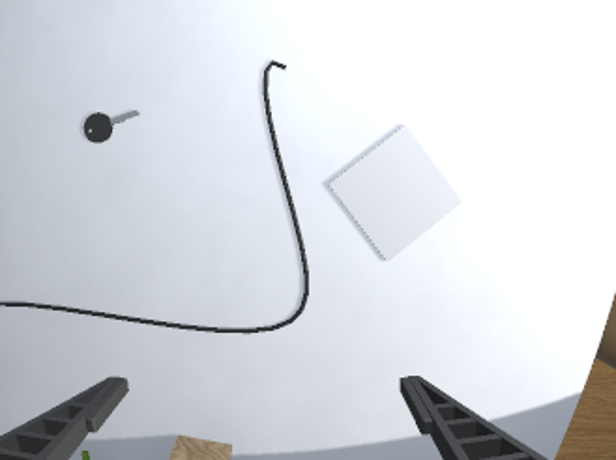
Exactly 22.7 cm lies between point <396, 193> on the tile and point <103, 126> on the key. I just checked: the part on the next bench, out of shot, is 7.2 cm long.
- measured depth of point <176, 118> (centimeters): 35.9
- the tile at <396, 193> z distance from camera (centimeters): 36.8
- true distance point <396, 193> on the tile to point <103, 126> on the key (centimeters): 22.7
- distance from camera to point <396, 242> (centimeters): 37.2
